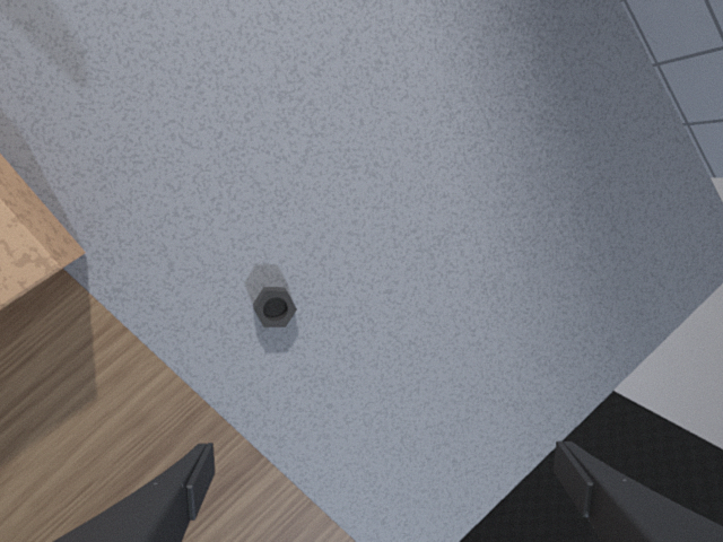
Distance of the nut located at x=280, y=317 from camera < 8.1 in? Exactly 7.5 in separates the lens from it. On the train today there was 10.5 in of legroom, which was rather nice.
Yes.
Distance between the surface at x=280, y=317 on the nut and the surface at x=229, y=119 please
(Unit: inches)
~2.9 in.
